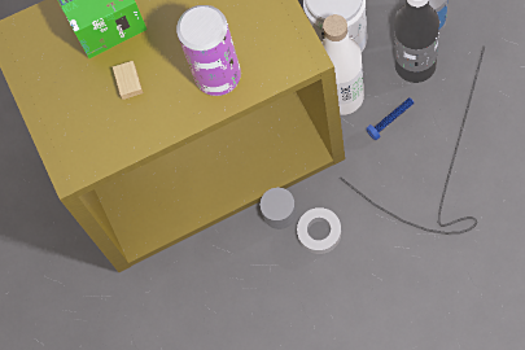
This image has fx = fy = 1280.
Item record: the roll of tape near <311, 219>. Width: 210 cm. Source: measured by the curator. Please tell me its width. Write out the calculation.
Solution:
210 cm can't be right, so I'll go by the picture.
Distance from the camera ≈ 170.6 cm
Edges: (297, 230), (340, 230)
Size in pixels = 340 − 297 = 43 px
Real size = distance from the camera × size in pixels / focal length = 170.6 × 43 / 1280 = 5.7 cm
